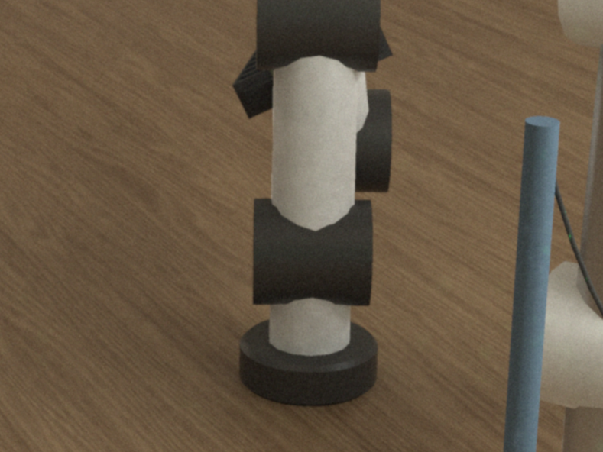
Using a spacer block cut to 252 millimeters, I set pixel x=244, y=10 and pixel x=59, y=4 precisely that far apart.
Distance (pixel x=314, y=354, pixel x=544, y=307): 521 millimeters.
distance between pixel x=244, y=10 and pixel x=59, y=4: 252 millimeters.
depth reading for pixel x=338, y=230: 1523 millimeters.
